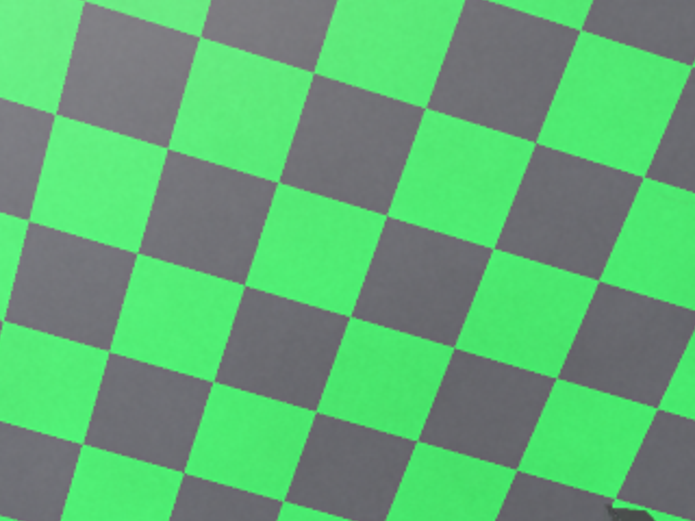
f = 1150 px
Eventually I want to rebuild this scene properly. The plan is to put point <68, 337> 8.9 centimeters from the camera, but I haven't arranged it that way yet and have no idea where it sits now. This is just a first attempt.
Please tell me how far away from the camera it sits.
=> 20.4 centimeters.
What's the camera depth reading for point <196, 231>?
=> 19.9 centimeters.
